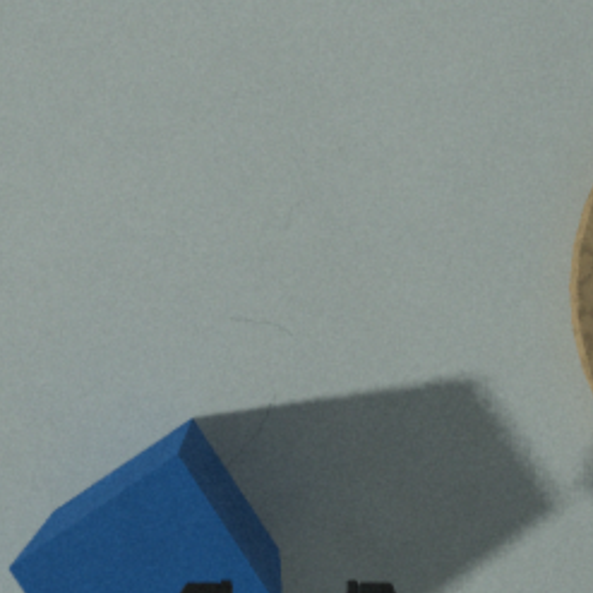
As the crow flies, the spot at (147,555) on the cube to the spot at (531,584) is 7.1 cm.
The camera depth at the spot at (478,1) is 15.8 cm.
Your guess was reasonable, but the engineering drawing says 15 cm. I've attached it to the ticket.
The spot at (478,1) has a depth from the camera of 15 cm.
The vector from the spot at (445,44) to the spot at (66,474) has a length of 9.4 cm.
